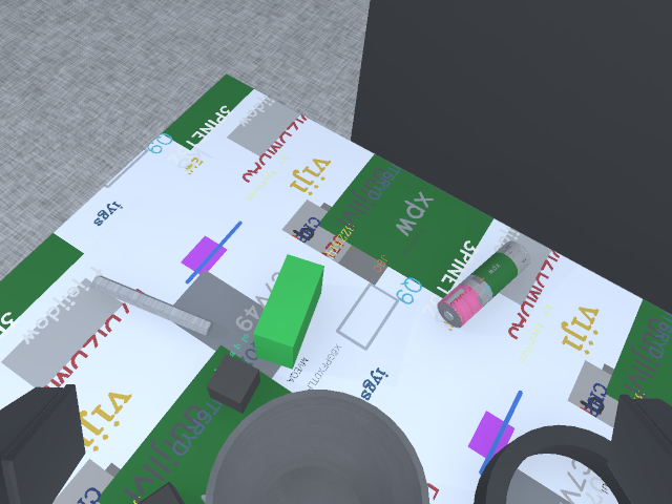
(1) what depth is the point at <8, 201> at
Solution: Approx. 1203 mm
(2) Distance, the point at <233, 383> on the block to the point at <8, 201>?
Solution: Approx. 1074 mm
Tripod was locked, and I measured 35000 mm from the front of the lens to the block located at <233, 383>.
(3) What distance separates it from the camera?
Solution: I think there's been a mix-up: it looks like 333 mm, not 35000 mm.
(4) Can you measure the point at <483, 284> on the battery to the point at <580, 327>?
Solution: Approx. 74 mm
